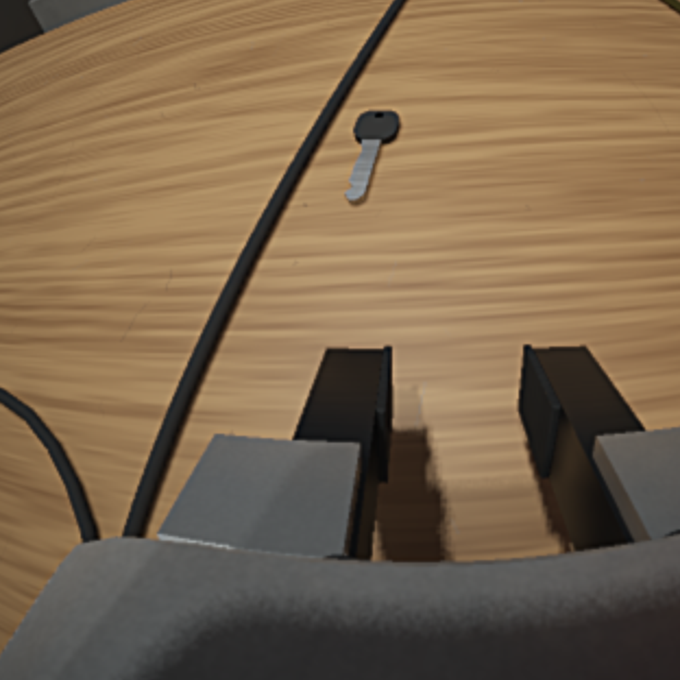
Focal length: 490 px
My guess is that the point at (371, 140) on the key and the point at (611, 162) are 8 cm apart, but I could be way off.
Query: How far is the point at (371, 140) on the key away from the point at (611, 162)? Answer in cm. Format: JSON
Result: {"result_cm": 10}
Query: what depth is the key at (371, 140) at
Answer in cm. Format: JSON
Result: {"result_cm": 19}
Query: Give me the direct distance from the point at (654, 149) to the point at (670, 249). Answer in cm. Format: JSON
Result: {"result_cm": 5}
